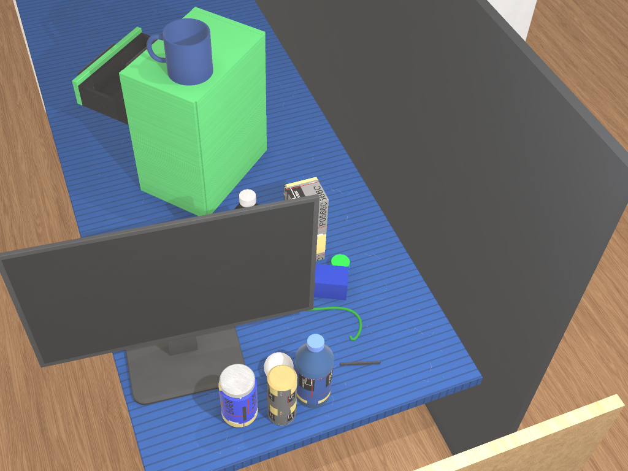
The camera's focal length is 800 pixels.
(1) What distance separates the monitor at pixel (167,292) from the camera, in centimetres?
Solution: 140 cm
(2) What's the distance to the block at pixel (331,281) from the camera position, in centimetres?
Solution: 165 cm
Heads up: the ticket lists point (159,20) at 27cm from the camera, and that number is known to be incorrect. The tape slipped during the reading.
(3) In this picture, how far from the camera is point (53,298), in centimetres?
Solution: 133 cm
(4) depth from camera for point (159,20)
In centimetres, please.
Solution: 230 cm
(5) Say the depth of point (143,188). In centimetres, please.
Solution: 185 cm
